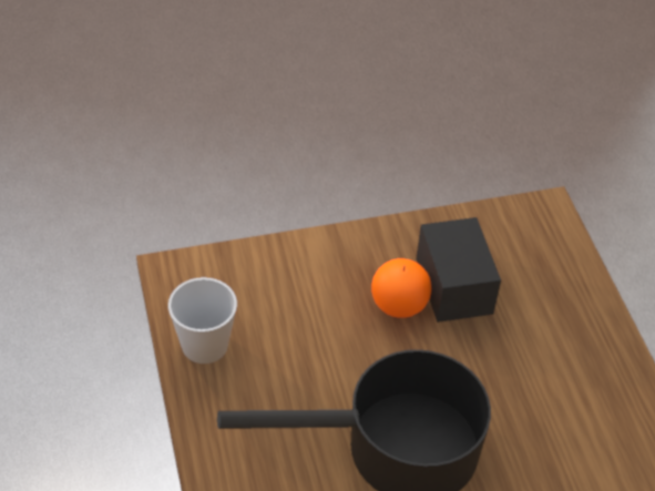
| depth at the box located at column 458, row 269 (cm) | 171 |
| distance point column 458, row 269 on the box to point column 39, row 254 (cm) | 122 |
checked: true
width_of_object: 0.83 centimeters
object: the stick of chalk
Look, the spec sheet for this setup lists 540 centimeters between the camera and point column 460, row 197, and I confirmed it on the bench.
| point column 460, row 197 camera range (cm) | 540 |
